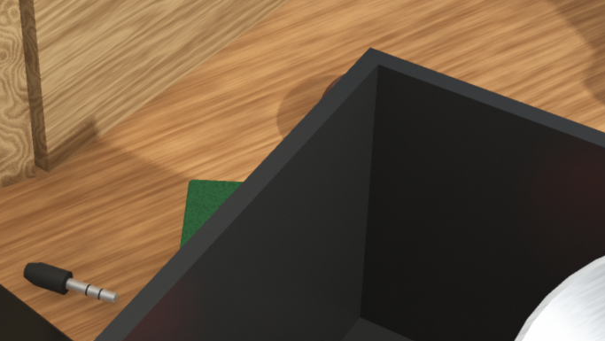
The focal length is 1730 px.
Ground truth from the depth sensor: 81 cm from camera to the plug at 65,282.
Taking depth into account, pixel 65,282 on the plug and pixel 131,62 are 13.9 cm apart.
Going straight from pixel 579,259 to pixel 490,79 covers 25.1 cm.
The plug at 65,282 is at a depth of 81 cm.
